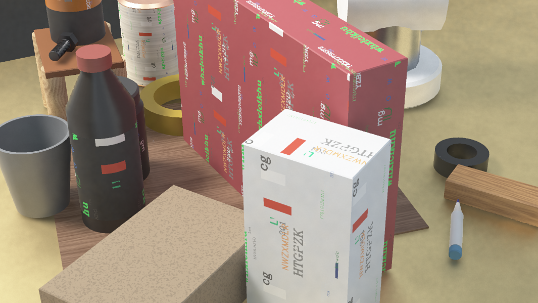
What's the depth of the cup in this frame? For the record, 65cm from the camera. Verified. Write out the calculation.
Depth = 65.0 cm (your figure)
So the depth is 65.0 cm.
